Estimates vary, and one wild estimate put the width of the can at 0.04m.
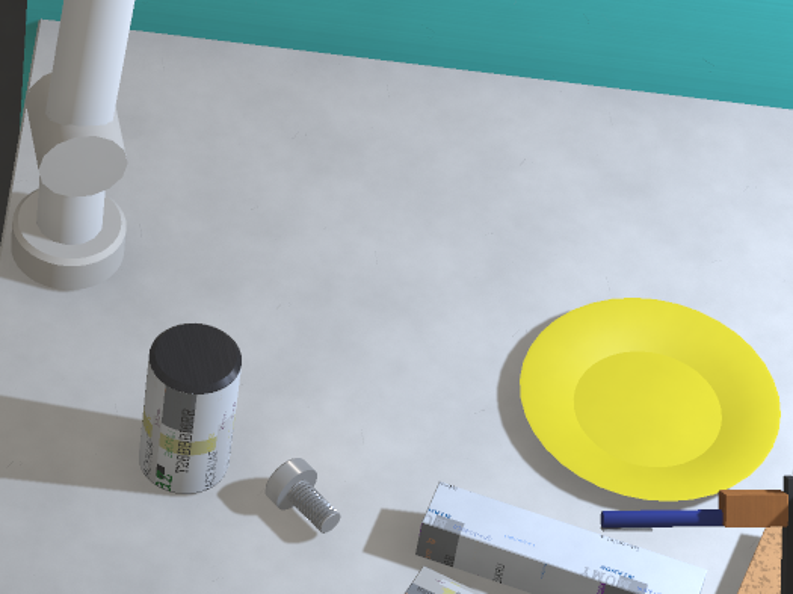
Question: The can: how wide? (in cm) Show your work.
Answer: Depth: about 263.0 cm
Endpoints: (144, 404), (234, 413)
Span in pixels = sqrt((234 - 144)^2 + (413 - 404)^2) = 90 px
Focal length: about 3680 px
Actual span = depth * span in pixels / focal length = 263.0 * 90 / 3680 = 6.4 cm
